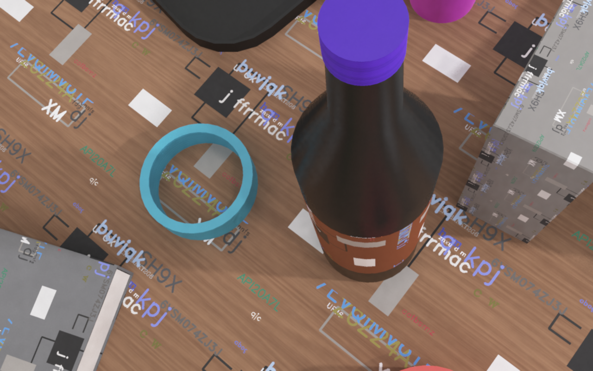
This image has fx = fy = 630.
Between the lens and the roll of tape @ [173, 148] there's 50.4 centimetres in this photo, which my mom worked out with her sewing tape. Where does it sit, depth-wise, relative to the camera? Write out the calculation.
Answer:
Distance from the camera ~ 50.4 cm (as stated)
So the depth is 50.4 cm.
